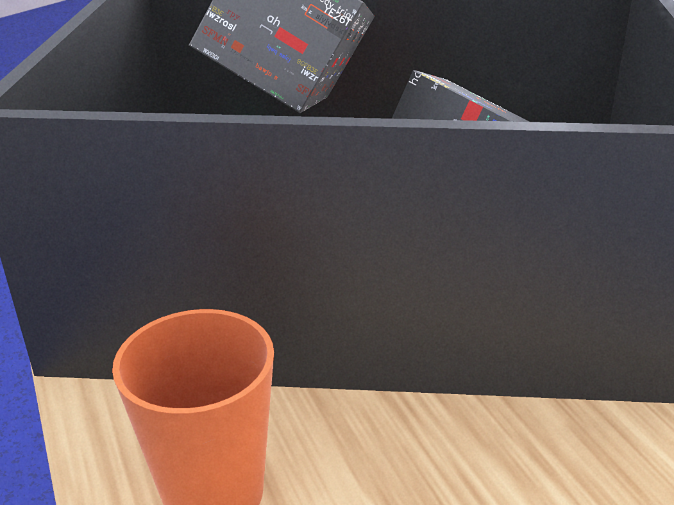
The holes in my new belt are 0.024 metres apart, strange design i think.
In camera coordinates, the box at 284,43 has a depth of 0.48 metres.
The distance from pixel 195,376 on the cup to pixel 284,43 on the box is 0.2 metres.
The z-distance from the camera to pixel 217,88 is 0.71 metres.
